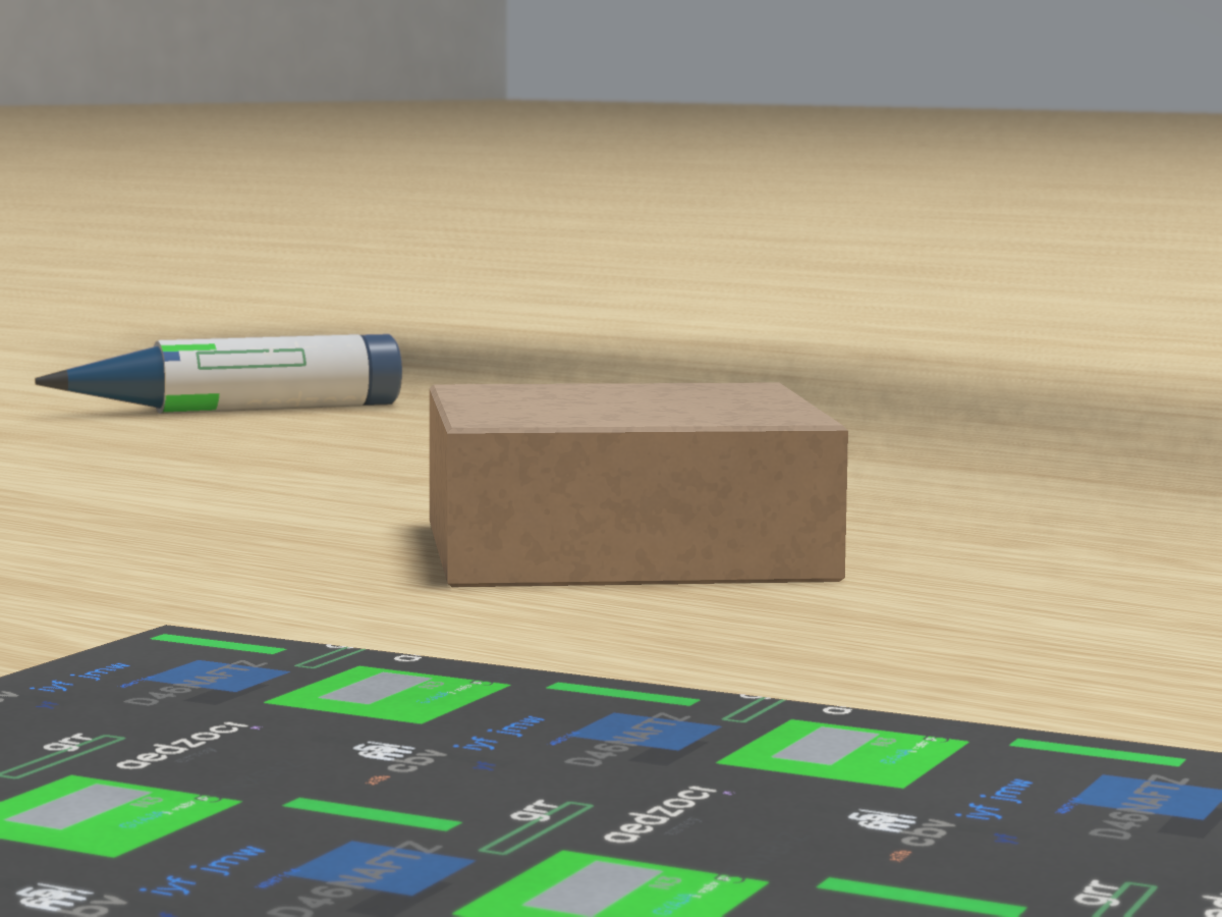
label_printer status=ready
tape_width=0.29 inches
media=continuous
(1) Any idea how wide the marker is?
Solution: 0.7 inches
